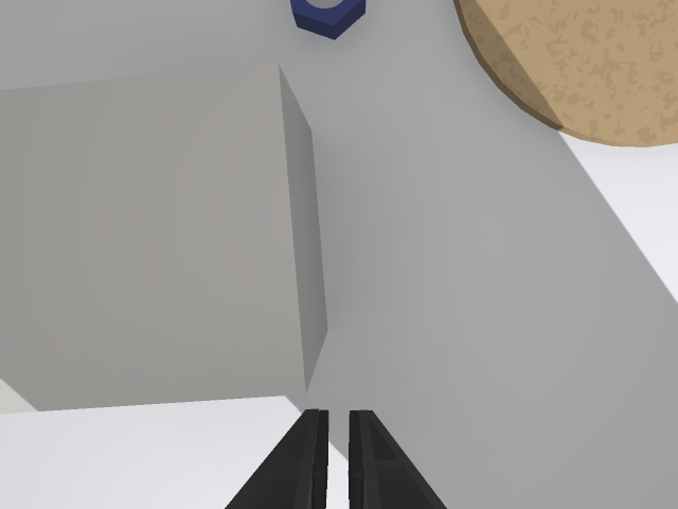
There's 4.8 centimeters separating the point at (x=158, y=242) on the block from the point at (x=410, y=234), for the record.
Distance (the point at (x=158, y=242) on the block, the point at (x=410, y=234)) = 4.8 centimeters
